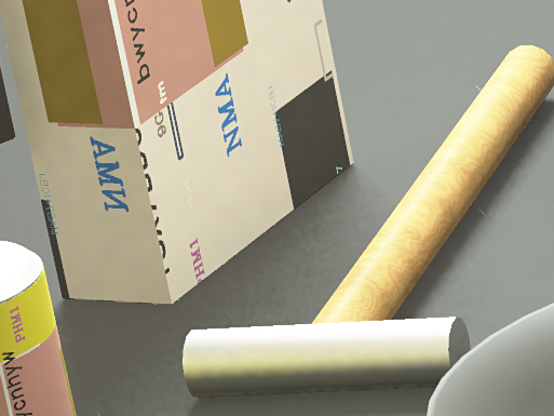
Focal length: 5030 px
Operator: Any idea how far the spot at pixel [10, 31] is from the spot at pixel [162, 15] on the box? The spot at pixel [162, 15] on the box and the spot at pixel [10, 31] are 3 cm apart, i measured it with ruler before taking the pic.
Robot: 3 cm.
